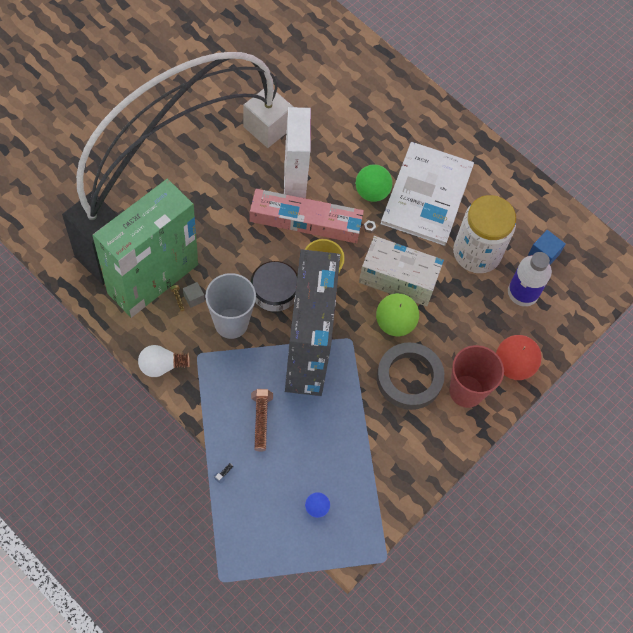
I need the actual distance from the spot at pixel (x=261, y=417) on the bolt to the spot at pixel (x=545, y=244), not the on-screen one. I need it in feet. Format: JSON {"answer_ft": 2}
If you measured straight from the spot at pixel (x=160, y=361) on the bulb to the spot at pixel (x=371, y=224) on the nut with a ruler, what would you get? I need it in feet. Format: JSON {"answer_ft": 1.5}
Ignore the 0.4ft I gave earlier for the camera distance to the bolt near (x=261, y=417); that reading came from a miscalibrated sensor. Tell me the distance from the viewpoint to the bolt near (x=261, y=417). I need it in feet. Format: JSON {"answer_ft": 6}
